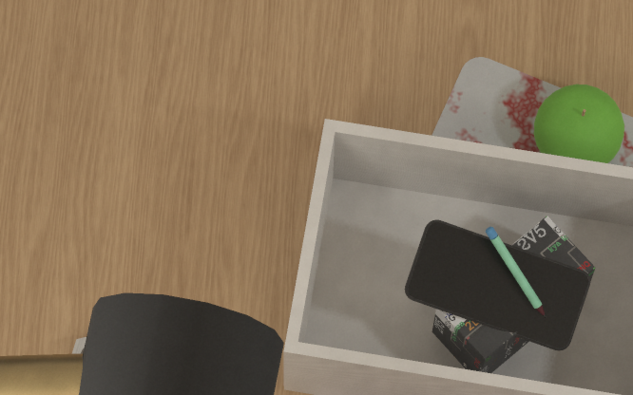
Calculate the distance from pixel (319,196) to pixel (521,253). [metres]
About 0.17 metres

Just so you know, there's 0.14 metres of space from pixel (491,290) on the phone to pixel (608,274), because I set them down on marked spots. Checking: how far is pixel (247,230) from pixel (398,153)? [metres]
About 0.16 metres

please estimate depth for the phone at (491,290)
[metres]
About 2.24 metres

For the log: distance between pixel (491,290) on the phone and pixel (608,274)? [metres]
0.14 metres

